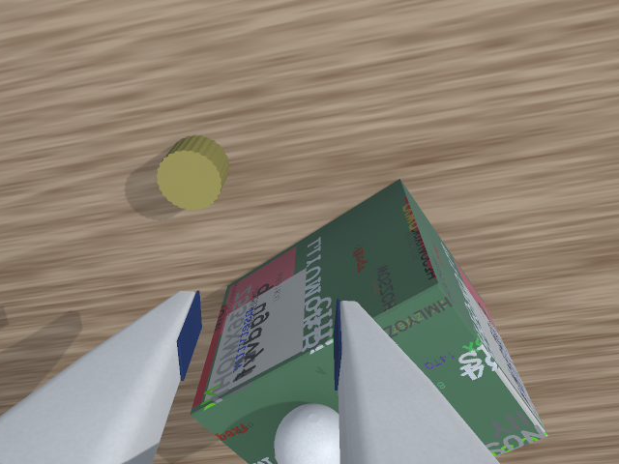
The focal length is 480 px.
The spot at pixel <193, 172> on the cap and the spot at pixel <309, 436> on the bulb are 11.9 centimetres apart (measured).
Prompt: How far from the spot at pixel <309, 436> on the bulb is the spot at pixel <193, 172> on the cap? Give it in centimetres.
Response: 11.9 centimetres

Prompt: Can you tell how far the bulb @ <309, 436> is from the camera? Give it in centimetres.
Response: 16.3 centimetres

